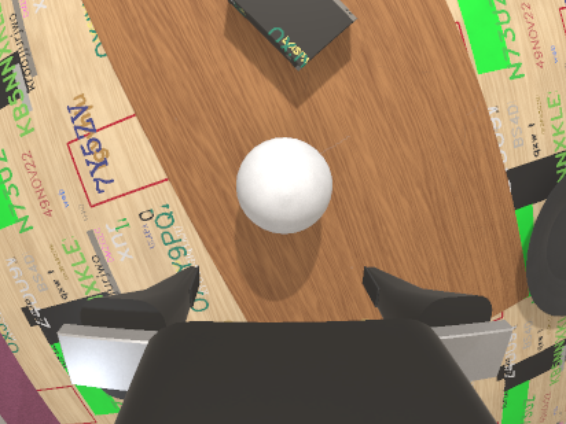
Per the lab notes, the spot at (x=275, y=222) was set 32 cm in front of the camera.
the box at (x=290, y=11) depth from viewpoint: 31 cm.
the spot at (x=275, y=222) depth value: 32 cm.
